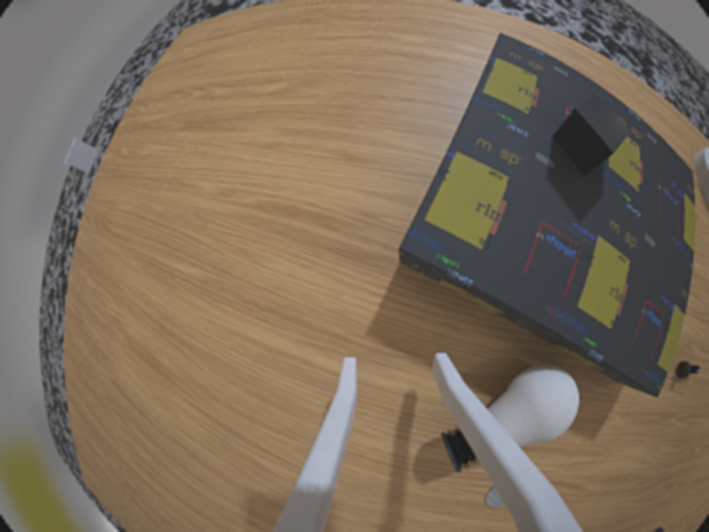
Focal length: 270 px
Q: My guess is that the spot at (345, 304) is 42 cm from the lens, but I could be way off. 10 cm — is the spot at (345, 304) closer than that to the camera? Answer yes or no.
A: No.
